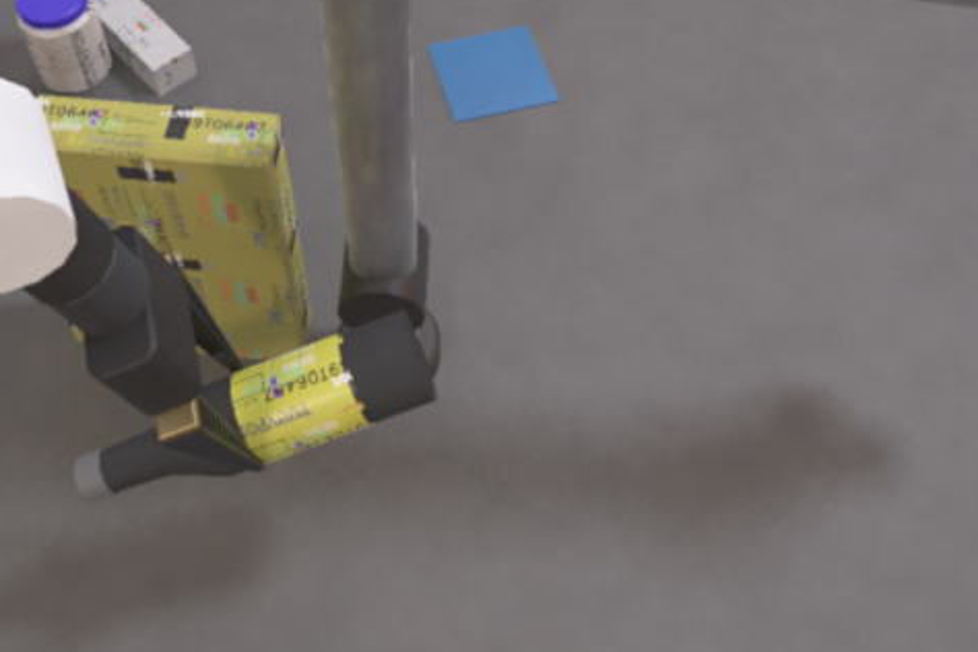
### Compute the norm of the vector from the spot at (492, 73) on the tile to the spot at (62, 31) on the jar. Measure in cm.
Around 42.4 cm.

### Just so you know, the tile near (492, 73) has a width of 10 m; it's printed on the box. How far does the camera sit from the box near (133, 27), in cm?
Estimated at 116.5 cm.

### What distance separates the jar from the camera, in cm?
Maybe 109.7 cm.

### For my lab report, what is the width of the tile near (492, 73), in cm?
About 10.5 cm, going by the photo. Is 10 m a typo?

